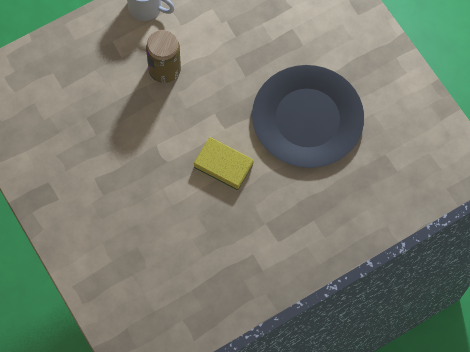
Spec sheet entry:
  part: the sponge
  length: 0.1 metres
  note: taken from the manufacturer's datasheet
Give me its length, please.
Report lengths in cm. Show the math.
Real size = 10.0 cm (given)
No estimate is needed, so the answer is 10.0 cm.
